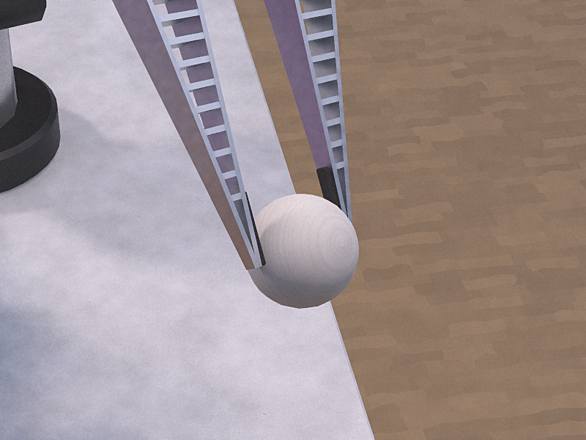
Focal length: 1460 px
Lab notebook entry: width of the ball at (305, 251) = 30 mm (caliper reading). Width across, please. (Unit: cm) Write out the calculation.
Physical span ≈ 3.0 cm (your figure)
There's nothing to calculate: the width is 3.0 cm.
